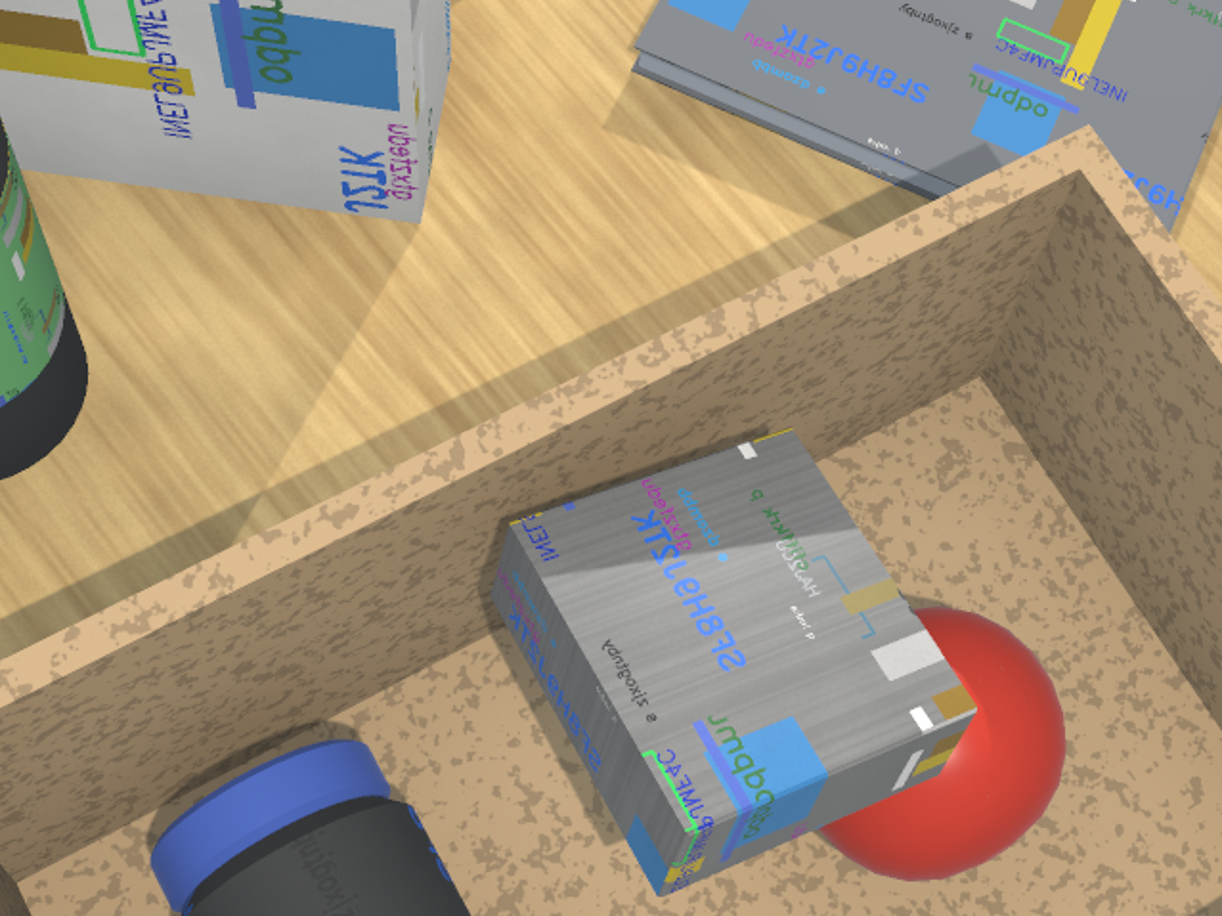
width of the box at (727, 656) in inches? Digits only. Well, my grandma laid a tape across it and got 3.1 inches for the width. 3.1
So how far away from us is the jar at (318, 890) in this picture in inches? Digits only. 19.4
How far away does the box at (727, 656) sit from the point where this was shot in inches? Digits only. 19.1
